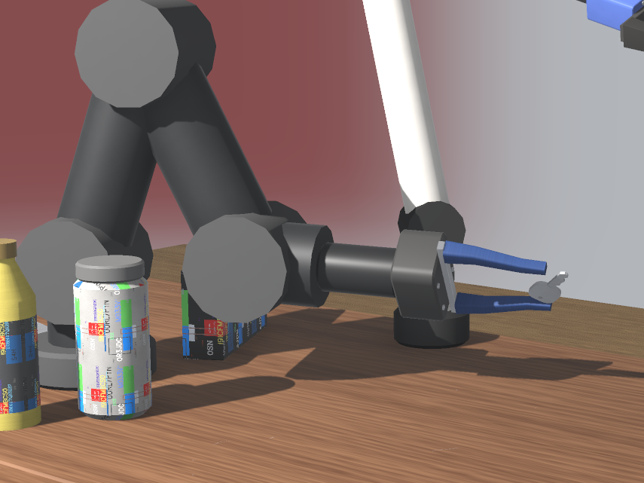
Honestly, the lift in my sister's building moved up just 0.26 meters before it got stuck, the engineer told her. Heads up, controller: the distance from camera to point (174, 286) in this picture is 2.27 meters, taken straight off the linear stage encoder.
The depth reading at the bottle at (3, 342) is 1.56 meters.
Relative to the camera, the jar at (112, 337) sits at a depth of 1.58 meters.
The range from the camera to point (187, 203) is 1.7 meters.
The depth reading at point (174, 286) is 2.27 meters.
